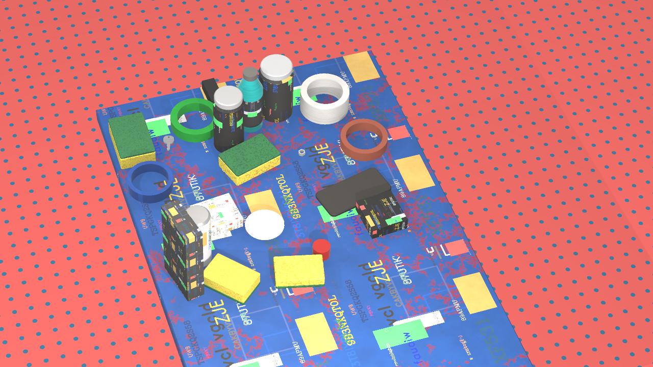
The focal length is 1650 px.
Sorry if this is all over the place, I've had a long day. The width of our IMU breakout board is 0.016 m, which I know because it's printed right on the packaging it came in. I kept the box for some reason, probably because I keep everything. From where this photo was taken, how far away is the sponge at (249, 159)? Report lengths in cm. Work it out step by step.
Real size ≈ 7.7 cm
Opposite edges: (241, 142), (257, 175)
Size in pixels = √((257 - 241)² + (175 - 142)²) = 37 px
Depth = focal length · real size / size in pixels = 1650 · 7.7 / 37 = 343.4 cm
